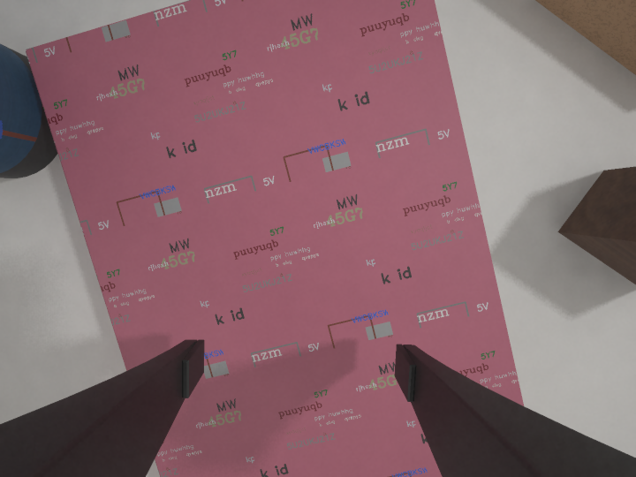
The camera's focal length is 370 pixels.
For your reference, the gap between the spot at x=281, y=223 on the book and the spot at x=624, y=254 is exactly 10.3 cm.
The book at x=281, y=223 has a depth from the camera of 11.2 cm.
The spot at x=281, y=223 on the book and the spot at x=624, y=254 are 10.3 cm apart.
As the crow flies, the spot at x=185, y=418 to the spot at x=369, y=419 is 5.9 cm.
